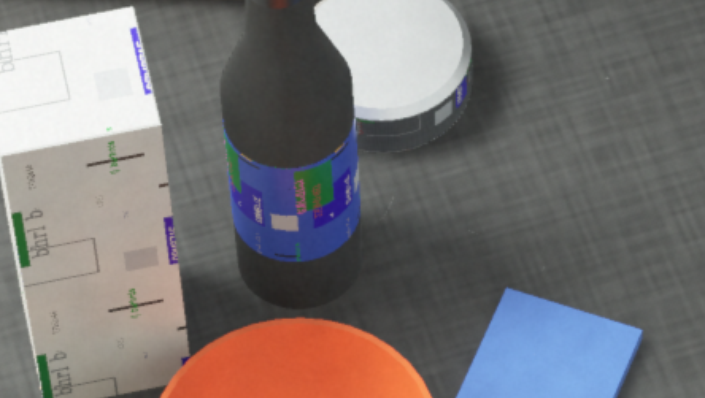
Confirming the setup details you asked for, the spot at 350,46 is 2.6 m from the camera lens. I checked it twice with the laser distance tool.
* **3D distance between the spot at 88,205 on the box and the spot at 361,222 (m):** 0.23
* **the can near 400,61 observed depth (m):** 2.59
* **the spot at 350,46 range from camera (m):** 2.6
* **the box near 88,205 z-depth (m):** 2.36
